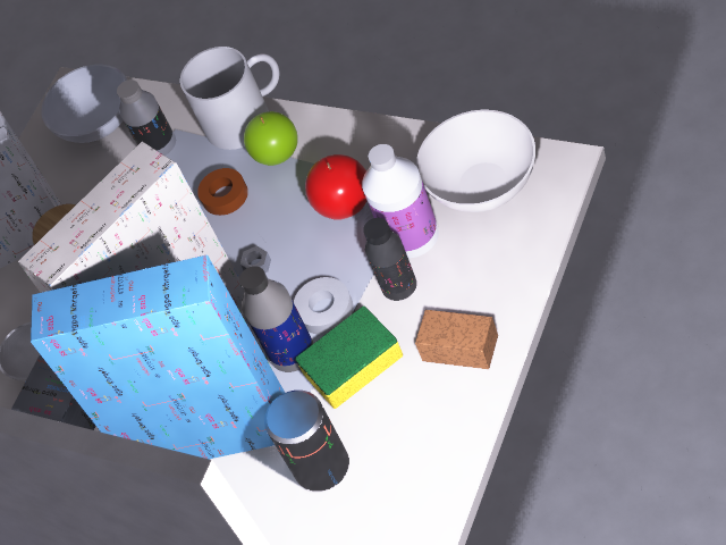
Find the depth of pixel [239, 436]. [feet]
approx. 6 ft
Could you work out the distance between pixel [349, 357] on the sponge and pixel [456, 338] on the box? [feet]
approx. 0.4 ft
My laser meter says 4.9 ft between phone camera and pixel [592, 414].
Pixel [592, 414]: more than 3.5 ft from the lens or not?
yes
